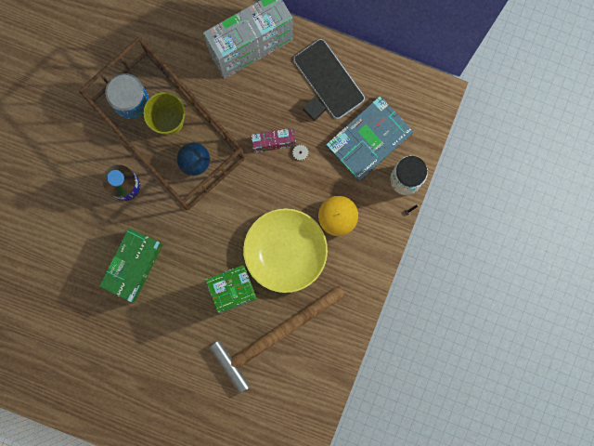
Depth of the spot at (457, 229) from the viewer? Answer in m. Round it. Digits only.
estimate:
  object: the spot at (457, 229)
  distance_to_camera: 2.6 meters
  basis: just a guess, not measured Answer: 3.4
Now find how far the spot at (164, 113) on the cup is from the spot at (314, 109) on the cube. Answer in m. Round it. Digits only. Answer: 0.3
